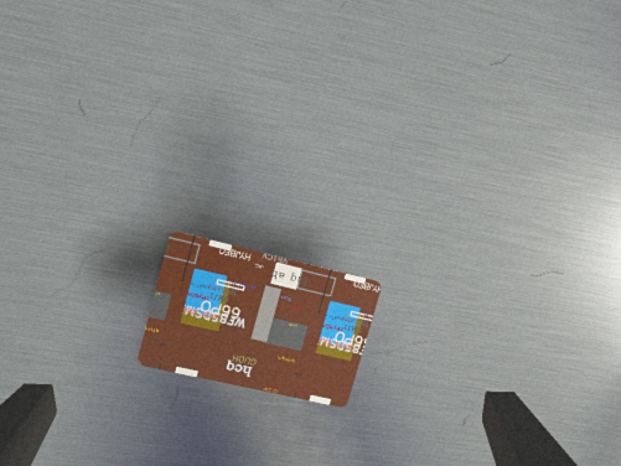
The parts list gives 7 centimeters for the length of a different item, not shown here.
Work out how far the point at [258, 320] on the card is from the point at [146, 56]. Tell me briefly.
Around 10.8 centimeters.
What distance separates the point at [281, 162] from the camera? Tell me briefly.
The camera is 24.3 centimeters from the point at [281, 162].
